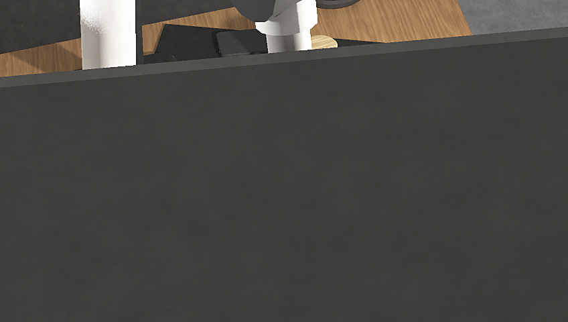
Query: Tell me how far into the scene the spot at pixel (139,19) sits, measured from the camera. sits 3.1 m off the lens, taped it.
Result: 3.1 m.
